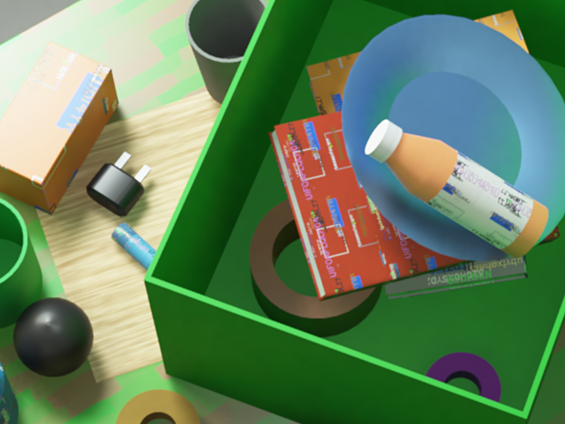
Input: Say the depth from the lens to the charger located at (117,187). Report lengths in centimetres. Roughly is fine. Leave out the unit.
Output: 169
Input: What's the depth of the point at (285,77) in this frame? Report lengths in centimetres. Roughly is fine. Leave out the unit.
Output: 169
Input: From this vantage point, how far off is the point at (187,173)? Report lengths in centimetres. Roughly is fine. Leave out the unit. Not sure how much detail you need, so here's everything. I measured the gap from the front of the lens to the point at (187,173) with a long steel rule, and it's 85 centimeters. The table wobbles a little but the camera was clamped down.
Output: 85
